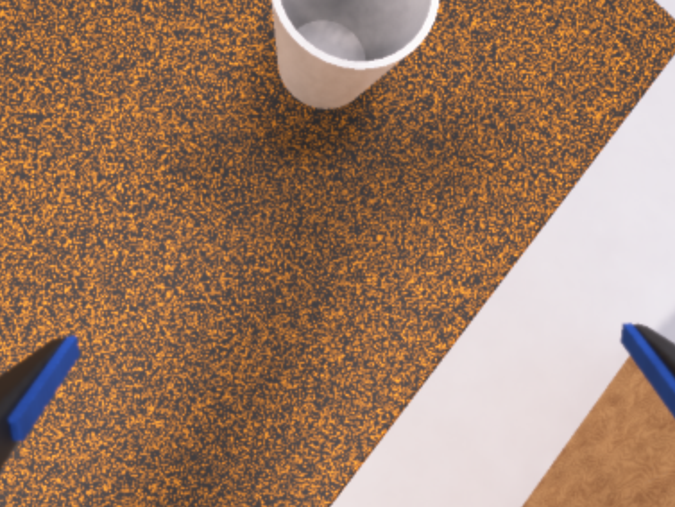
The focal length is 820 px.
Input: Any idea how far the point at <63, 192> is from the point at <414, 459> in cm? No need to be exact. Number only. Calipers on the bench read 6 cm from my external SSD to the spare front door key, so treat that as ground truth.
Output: 74
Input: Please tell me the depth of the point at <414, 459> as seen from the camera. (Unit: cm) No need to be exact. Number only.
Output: 105
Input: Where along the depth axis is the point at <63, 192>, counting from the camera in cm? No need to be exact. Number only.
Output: 43
